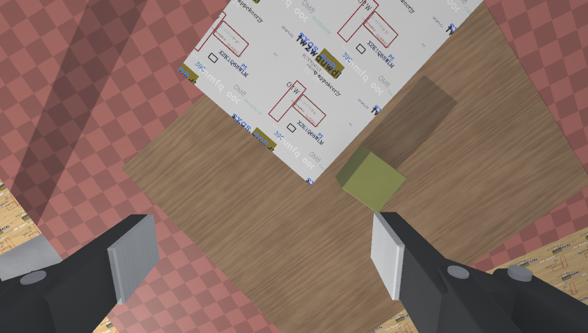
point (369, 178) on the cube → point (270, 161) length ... 12.2 cm.
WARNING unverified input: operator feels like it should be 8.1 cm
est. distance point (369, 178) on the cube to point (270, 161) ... 12.2 cm.
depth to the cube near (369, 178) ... 30.2 cm.
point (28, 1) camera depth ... 30.9 cm.
